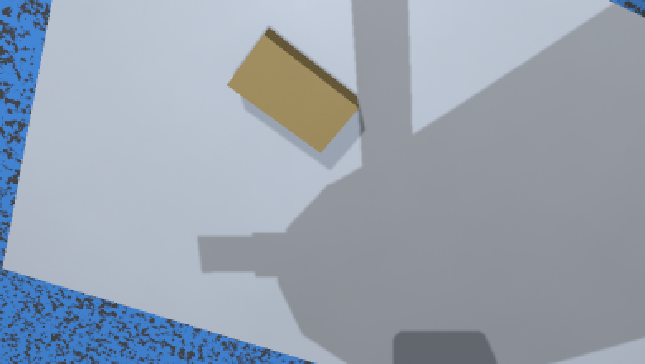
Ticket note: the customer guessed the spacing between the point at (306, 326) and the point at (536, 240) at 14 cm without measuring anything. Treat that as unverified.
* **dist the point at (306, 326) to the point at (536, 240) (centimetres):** 12
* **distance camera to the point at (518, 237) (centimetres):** 23
